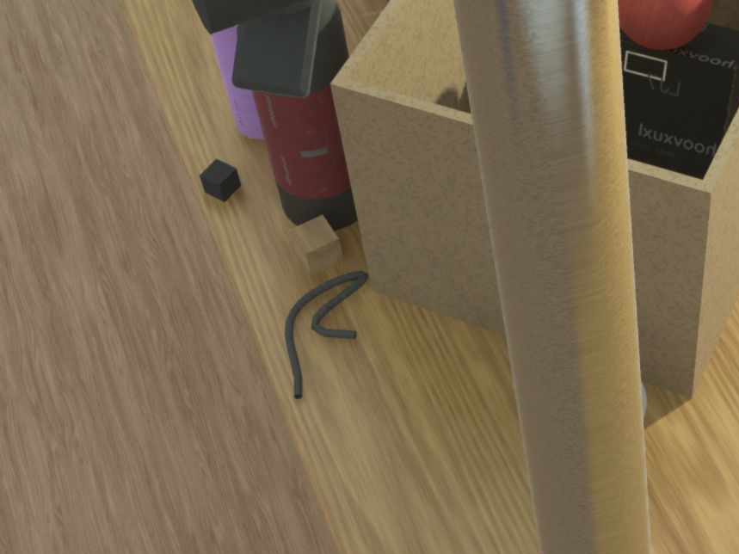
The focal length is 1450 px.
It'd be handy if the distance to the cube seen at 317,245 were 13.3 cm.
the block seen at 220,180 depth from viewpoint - 117.5 cm
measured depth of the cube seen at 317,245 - 111.6 cm
